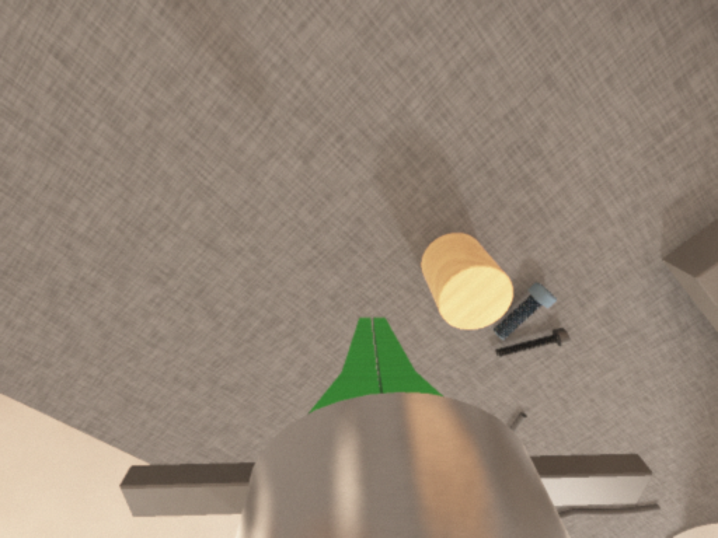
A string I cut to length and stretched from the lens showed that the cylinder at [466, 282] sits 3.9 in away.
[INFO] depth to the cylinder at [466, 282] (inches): 3.9
